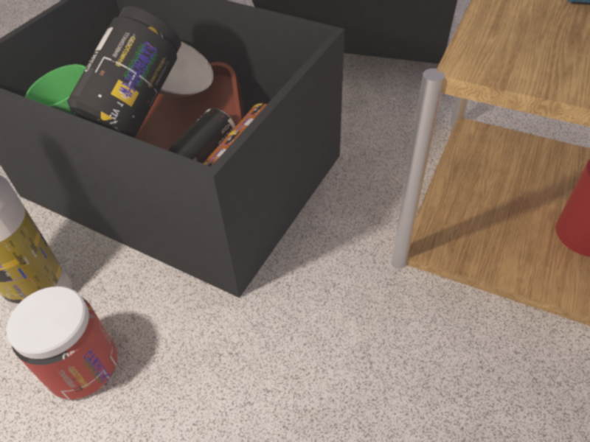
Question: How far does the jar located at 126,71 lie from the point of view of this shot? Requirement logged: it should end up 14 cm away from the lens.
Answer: 61.2 cm from the camera.

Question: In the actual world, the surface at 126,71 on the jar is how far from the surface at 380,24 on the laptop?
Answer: They're about 48.7 cm apart.

